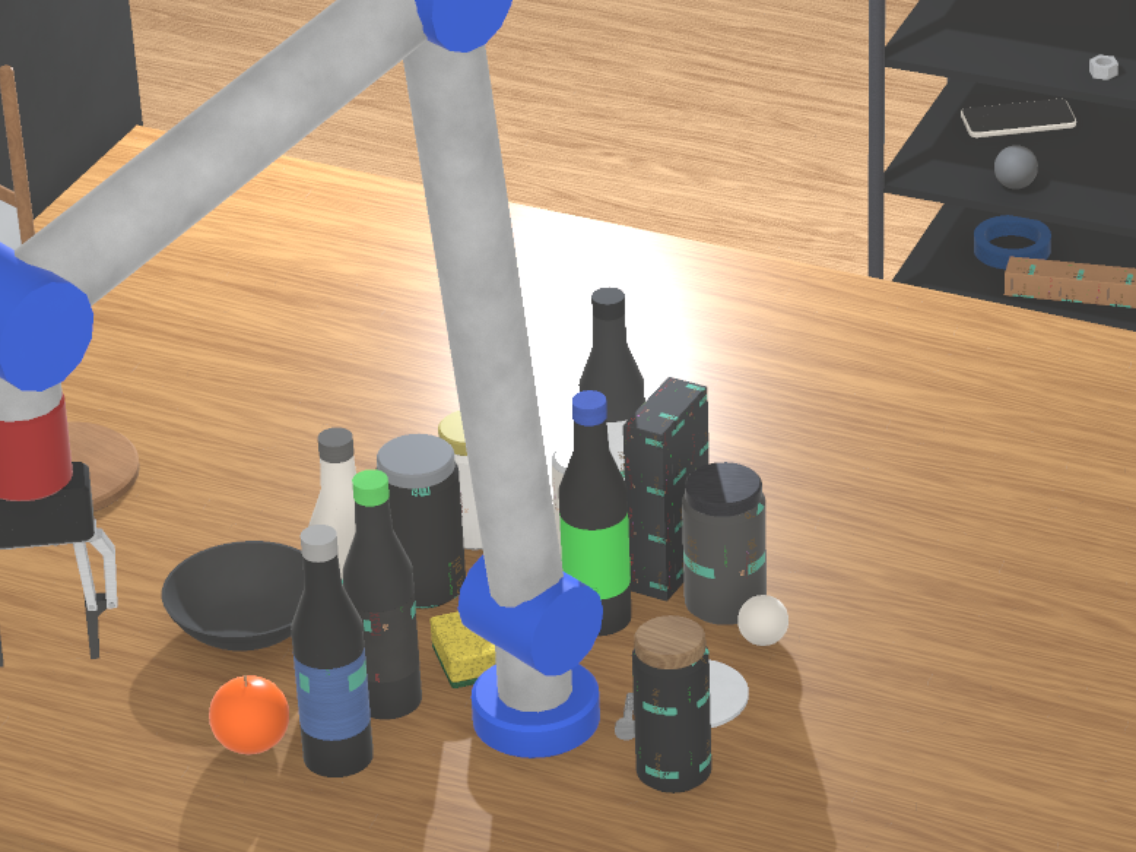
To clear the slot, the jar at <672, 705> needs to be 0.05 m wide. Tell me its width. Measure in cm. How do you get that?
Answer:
Depth ≈ 342.2 cm
Endpoints: (634, 705), (709, 703)
Span in pixels = √((709 − 634)² + (705 − 703)²) = 75 px
Focal length ≈ 4120 px
True span = depth × span in pixels ÷ focal length = 342.2 × 75 ÷ 4120 = 6.2 cm
